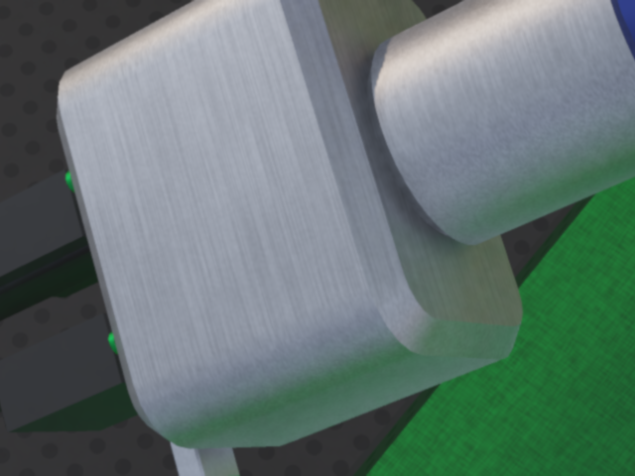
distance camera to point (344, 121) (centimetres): 32.5
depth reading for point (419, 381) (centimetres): 34.8
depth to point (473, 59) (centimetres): 31.8
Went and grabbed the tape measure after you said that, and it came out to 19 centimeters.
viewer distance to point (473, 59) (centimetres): 19
